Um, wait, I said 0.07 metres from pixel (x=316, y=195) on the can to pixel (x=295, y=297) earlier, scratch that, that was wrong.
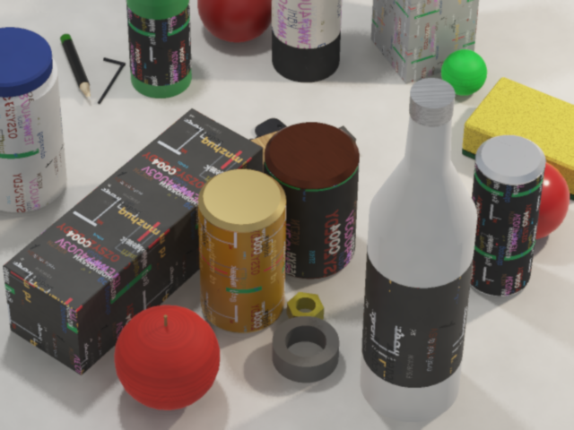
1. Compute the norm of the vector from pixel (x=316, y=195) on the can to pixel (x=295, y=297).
Looks like 0.09 metres.
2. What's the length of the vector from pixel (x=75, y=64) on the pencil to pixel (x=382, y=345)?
Approximately 0.46 metres.
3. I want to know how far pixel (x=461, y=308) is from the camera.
Roughly 1.58 metres from the viewpoint.
